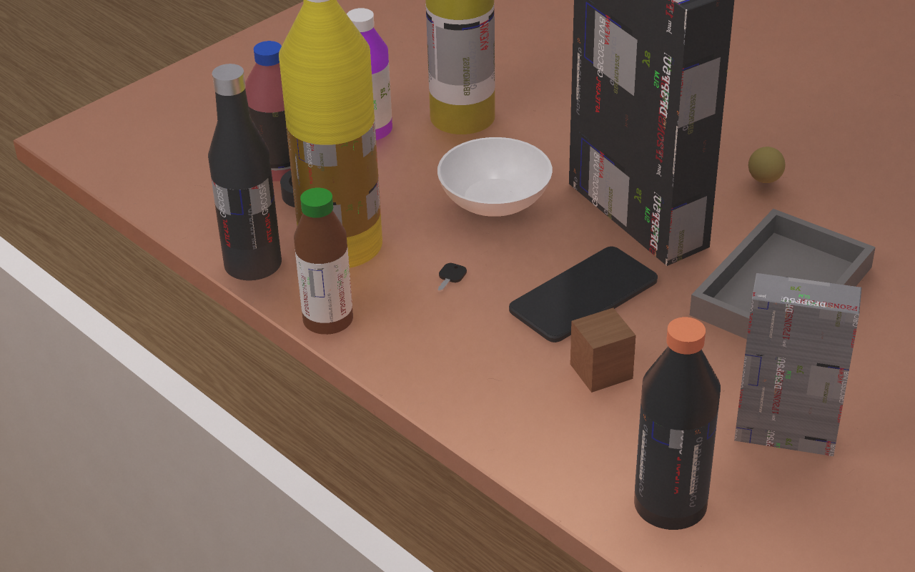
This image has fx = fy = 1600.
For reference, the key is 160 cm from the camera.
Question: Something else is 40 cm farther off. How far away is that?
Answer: 200 cm

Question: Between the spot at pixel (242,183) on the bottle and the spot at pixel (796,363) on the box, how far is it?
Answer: 55 cm

